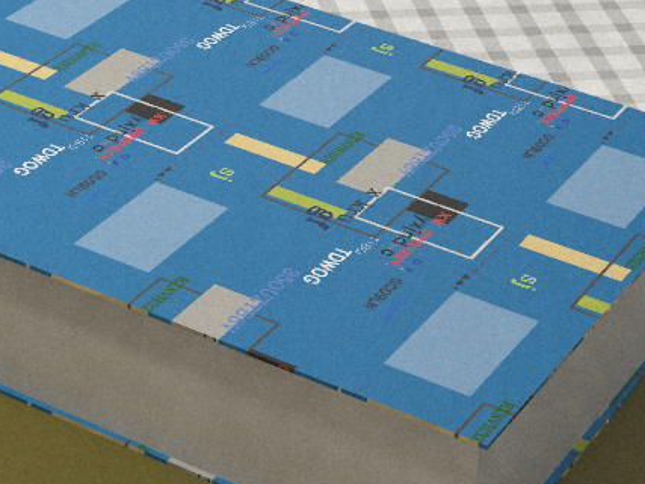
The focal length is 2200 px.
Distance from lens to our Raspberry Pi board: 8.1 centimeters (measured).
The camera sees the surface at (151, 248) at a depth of 44.4 centimeters.
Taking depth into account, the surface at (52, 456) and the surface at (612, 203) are 13 centimeters apart.
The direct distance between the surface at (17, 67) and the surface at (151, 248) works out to 8.3 centimeters.
